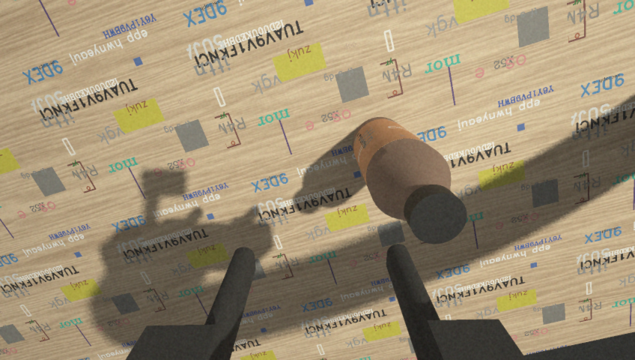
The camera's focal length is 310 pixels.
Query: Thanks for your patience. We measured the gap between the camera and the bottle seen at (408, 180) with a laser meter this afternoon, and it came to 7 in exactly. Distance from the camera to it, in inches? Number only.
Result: 7
